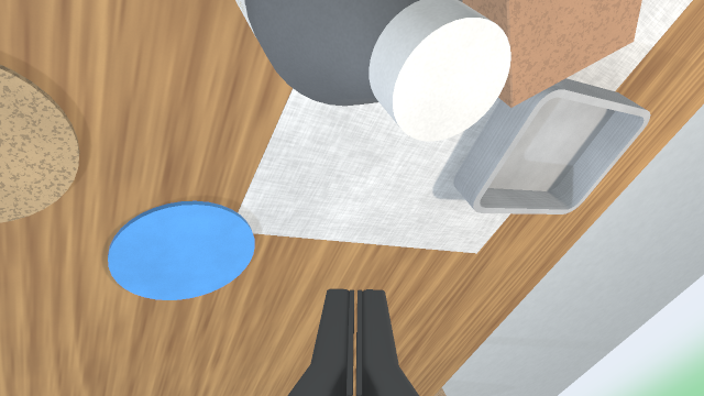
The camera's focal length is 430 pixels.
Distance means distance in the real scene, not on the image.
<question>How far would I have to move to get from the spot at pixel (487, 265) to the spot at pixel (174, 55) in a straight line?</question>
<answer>42.2 cm</answer>
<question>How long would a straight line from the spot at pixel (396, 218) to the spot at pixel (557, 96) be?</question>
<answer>16.4 cm</answer>
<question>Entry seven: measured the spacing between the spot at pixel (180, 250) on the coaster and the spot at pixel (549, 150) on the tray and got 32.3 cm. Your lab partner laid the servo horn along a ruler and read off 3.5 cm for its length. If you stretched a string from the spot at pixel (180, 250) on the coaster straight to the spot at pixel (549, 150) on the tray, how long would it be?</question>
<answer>32.3 cm</answer>
